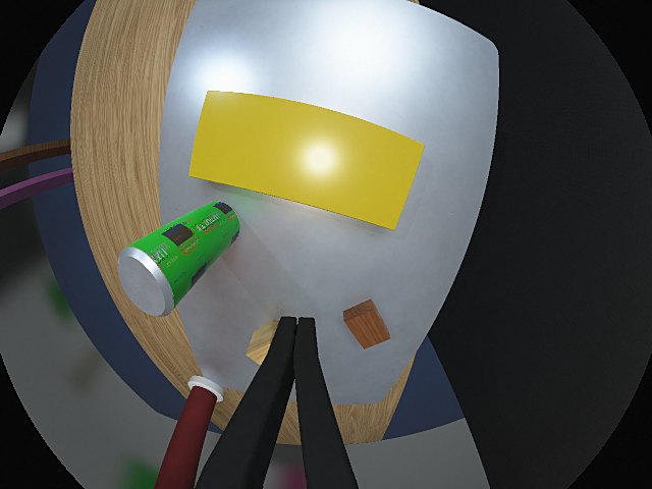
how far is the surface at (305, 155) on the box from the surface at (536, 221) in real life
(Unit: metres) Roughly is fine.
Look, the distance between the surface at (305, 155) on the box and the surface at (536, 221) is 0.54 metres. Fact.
0.54 metres.
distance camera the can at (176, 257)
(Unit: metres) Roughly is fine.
0.11 metres.
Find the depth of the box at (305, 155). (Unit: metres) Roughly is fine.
0.17 metres.
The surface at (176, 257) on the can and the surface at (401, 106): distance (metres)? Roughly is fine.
0.24 metres.
